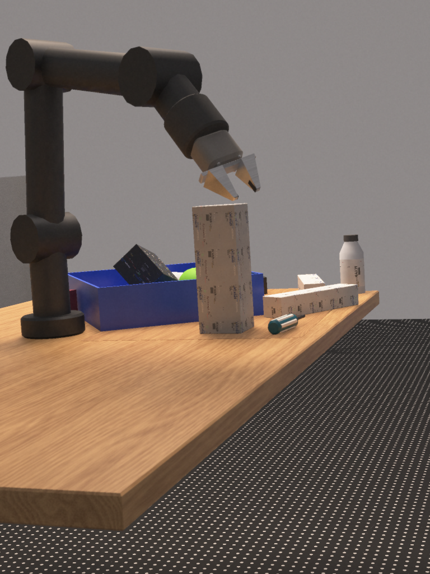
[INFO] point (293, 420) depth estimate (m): 3.61
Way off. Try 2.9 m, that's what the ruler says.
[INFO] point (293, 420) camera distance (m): 2.9
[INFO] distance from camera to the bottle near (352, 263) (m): 1.5
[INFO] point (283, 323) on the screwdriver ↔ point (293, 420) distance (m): 1.82
